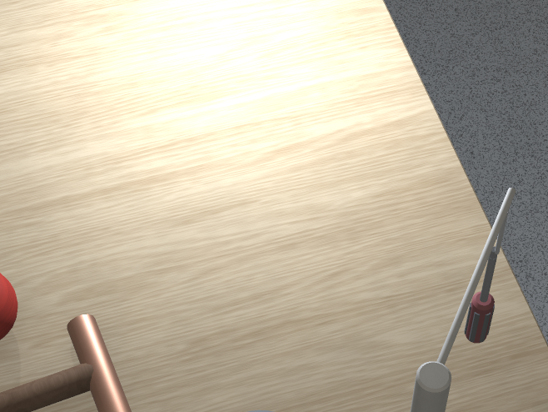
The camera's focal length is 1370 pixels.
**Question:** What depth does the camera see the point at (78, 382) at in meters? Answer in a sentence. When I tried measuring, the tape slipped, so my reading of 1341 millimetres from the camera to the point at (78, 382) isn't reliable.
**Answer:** That's 1.202 meters.

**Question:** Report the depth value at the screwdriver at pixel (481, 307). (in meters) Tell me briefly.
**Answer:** 1.163 meters or so.

